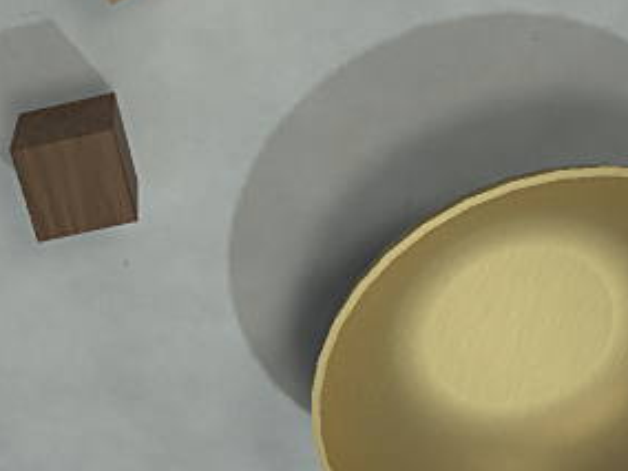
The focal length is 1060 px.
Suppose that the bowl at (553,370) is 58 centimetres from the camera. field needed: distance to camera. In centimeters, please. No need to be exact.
It's 58 centimetres away.
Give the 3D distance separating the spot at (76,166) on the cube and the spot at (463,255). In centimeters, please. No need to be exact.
Straight line: 20 centimetres.
